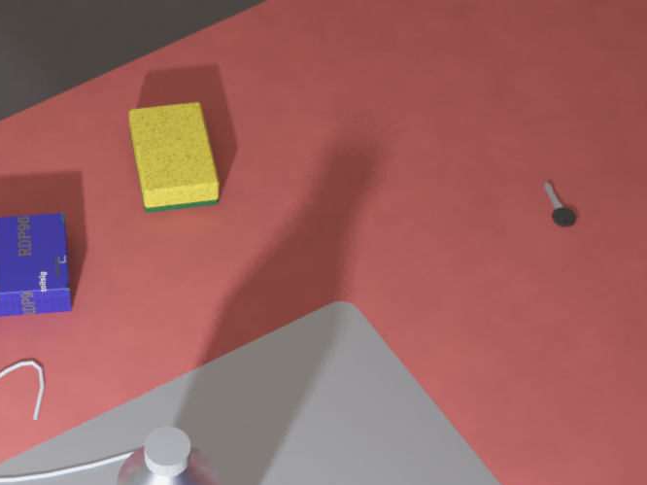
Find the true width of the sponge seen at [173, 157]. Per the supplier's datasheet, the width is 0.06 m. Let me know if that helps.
0.06 m.
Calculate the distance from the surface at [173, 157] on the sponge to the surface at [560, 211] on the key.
0.31 m.
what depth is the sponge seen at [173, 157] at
1.12 m.
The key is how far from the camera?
1.13 m.
